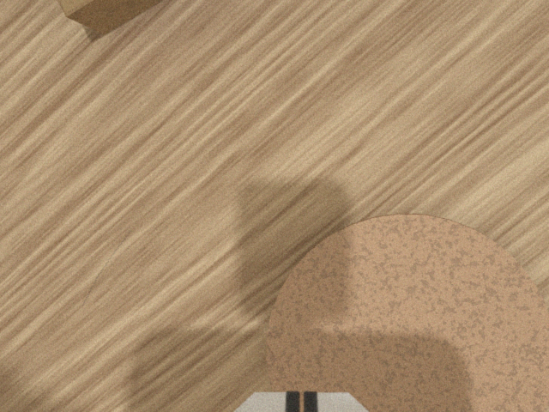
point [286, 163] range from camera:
22.4 cm
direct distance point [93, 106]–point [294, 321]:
10.7 cm
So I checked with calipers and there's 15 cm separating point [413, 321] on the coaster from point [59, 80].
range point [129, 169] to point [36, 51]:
5.4 cm
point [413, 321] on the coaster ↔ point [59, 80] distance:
15 cm
